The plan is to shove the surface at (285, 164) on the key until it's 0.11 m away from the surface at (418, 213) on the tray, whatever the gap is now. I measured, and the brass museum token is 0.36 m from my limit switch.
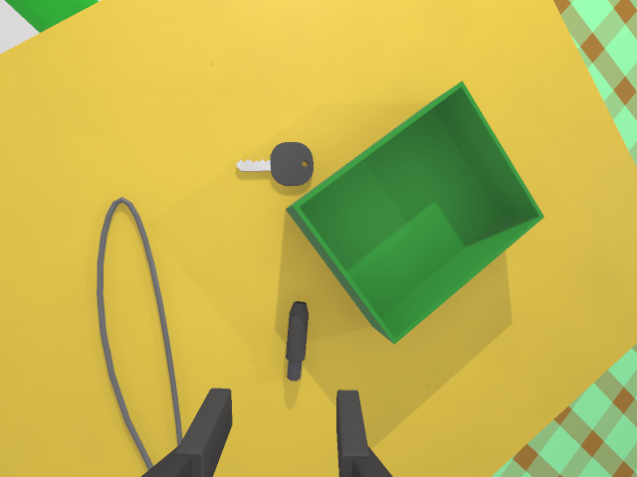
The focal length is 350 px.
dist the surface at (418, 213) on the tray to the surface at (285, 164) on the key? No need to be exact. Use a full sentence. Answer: The surface at (418, 213) on the tray and the surface at (285, 164) on the key are 0.1 m apart.
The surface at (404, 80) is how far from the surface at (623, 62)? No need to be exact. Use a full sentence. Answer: Measured point to point, the surface at (623, 62) and the surface at (404, 80) are 0.19 m apart.
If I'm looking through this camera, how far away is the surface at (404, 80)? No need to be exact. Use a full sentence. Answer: The camera is separated from the surface at (404, 80) by 0.24 m.
